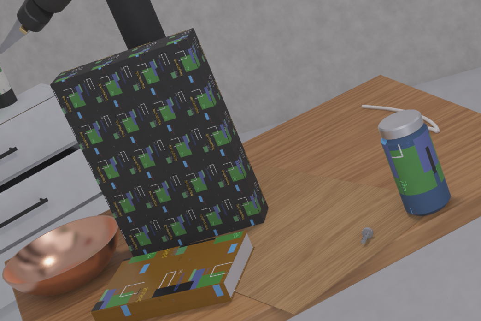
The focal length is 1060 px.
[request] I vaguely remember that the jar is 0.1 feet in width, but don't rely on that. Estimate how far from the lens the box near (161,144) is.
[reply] approx. 4.8 feet
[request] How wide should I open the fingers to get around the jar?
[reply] approx. 0.2 feet
